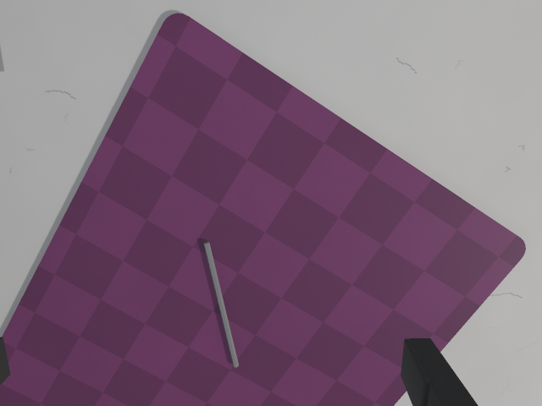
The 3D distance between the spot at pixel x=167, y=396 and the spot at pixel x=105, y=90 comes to 6.8 in.
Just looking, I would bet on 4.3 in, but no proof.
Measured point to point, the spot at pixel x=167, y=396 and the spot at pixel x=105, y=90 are 6.8 in apart.
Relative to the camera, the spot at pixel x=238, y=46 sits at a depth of 7.4 in.
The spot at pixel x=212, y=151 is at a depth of 7.9 in.
